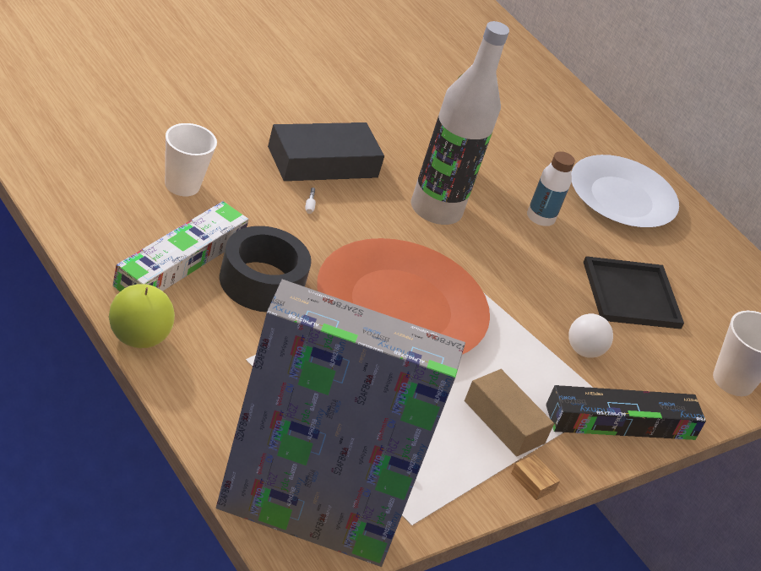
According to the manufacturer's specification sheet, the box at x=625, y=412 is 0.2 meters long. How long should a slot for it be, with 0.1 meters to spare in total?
It works out to 0.3 meters.
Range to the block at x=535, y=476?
The depth is 1.8 meters.
